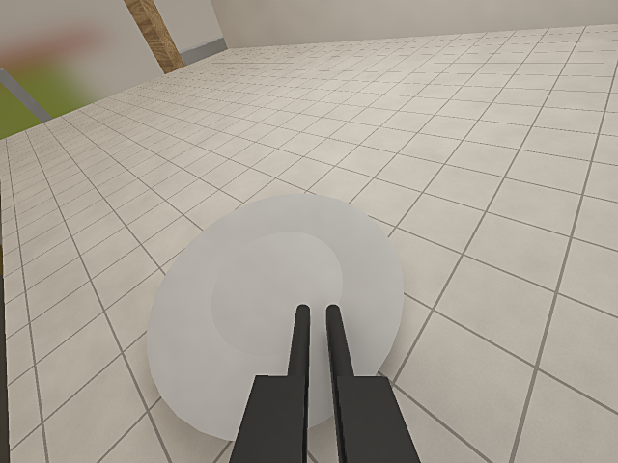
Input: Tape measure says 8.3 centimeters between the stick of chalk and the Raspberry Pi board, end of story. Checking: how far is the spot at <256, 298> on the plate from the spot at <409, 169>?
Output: 20.2 centimeters
